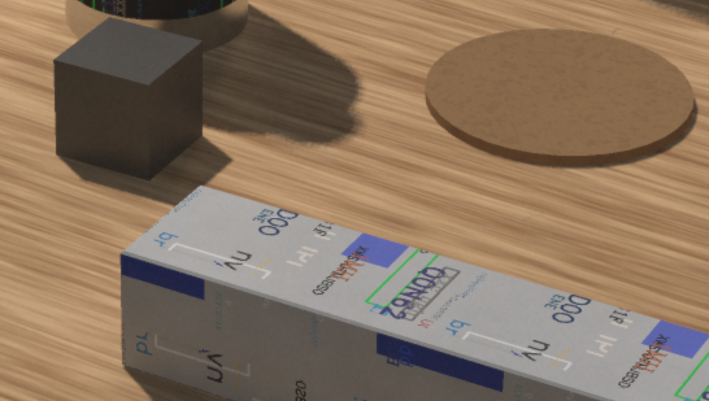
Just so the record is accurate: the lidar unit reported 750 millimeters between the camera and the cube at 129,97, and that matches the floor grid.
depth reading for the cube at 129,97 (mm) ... 750
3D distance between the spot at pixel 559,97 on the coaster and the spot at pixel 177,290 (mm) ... 163
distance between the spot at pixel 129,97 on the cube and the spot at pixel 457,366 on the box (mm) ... 146
